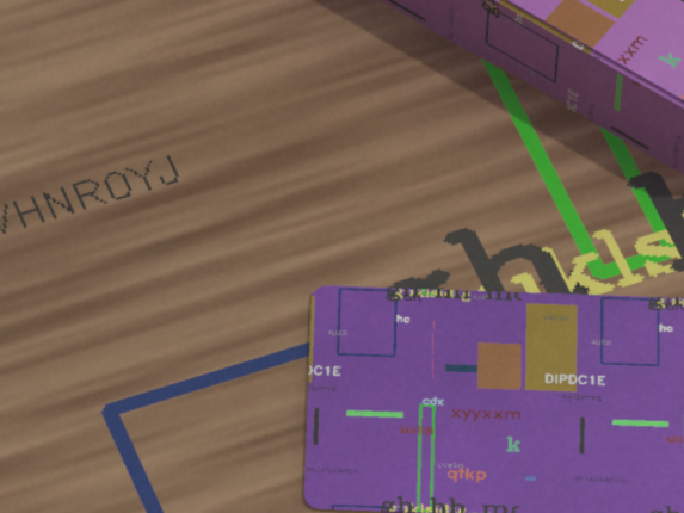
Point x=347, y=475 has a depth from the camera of 124 centimetres.
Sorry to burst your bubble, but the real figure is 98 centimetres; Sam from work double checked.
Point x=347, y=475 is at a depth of 98 centimetres.
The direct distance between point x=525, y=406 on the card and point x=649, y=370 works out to 2 centimetres.
